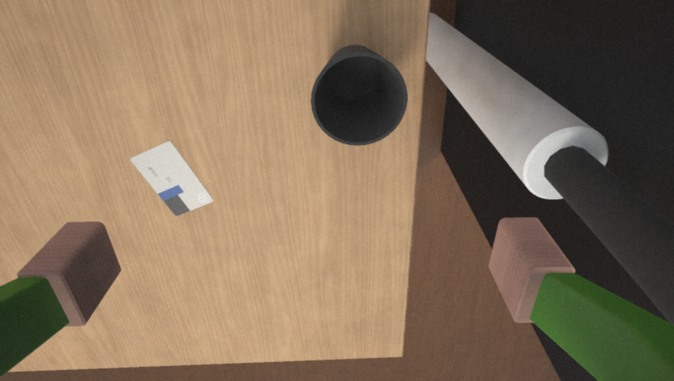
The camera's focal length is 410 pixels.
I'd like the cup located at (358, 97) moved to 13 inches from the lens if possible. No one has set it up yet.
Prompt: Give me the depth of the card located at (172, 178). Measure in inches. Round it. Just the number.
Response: 18

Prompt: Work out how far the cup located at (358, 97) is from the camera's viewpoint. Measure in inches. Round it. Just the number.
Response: 16

